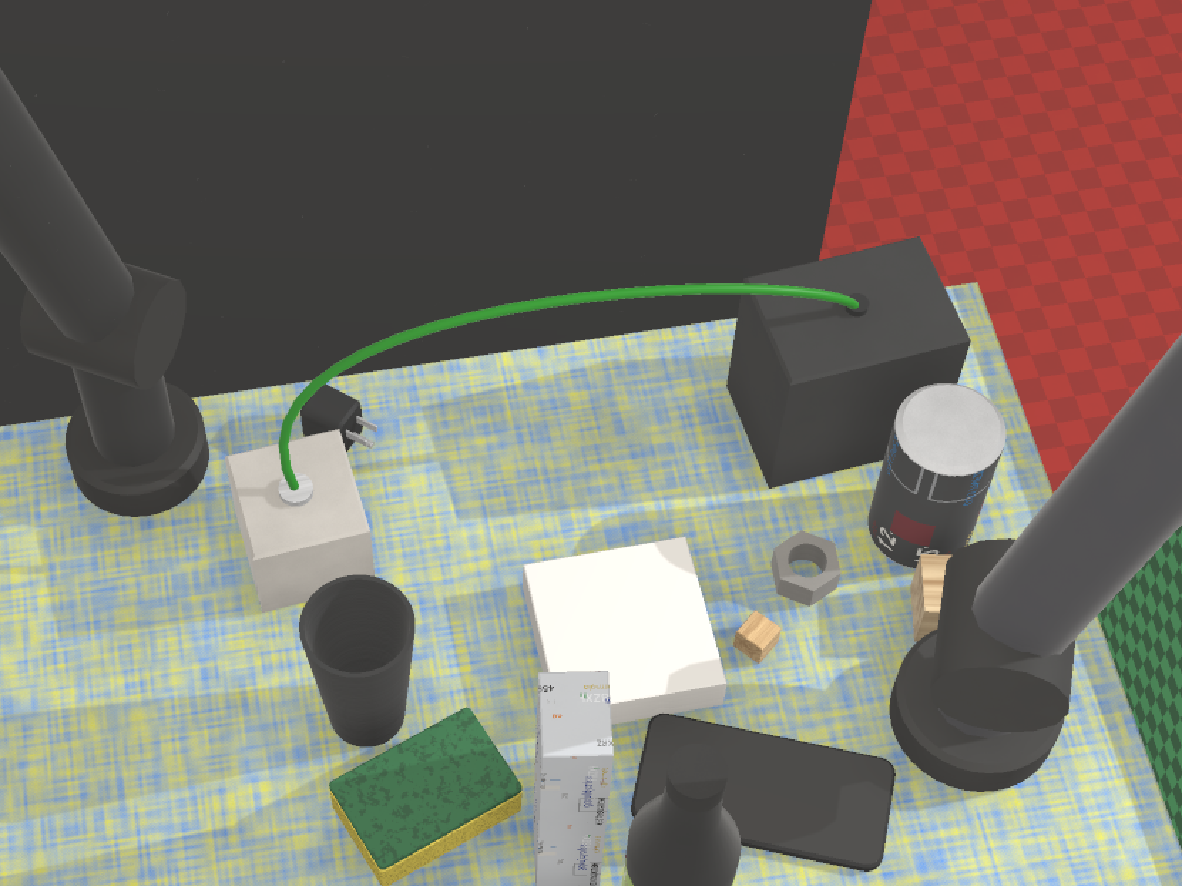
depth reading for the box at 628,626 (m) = 1.36
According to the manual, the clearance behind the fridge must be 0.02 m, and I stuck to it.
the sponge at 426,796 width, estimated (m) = 0.07
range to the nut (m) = 1.41
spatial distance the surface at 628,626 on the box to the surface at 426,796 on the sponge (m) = 0.17
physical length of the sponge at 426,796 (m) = 0.1
